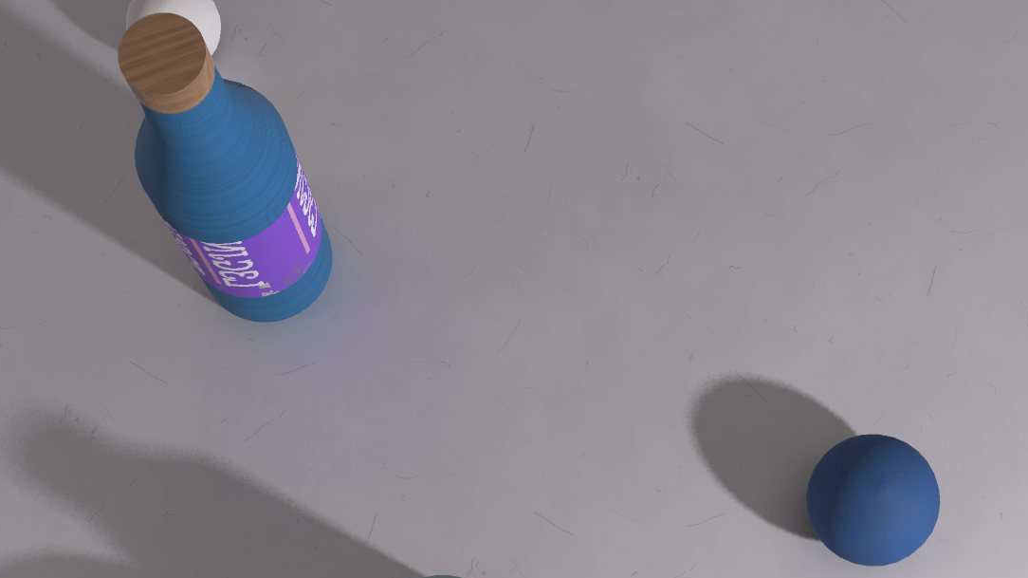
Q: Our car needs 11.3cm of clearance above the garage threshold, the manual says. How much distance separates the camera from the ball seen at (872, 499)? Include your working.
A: Actual size ≈ 5.5 cm
Opposite edges: (806, 500), (939, 500)
Apparent size = 939 - 806 = 133 px
Focal length ≈ 1910 px
Depth = focal length * actual size / apparent size = 1910 * 5.5 / 133 = 79.0 cm
